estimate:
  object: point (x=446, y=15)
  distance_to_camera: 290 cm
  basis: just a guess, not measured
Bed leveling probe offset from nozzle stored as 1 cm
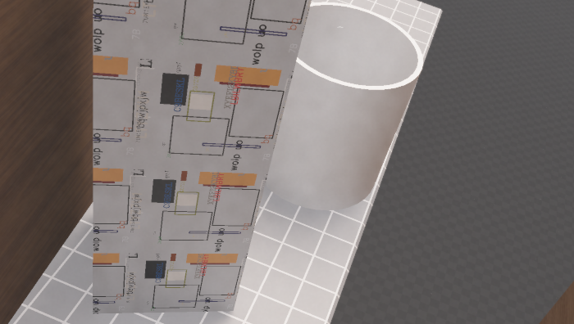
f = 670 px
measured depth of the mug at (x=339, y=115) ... 36 cm
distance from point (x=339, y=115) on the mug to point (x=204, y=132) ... 12 cm
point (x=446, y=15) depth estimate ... 226 cm
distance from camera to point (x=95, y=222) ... 29 cm
